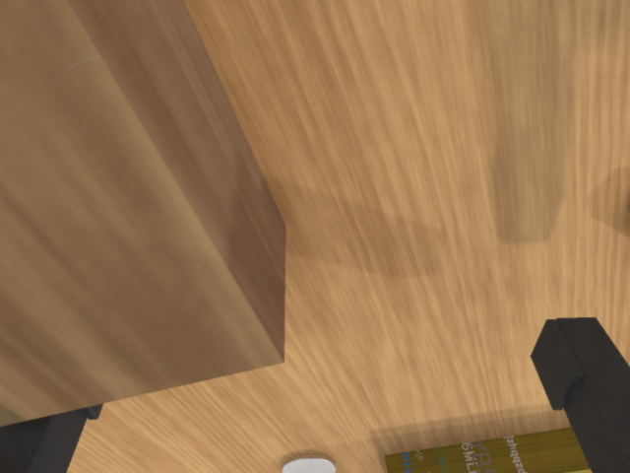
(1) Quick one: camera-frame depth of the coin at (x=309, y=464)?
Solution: approximately 17.4 centimeters
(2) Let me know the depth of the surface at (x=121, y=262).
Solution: approximately 6.2 centimeters
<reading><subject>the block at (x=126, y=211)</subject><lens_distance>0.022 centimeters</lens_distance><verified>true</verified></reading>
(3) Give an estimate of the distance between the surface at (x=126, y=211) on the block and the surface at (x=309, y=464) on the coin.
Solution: approximately 14.6 centimeters
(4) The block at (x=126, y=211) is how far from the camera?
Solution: About 5.7 centimeters, going by the photo. Is 0.022 centimeters a typo?
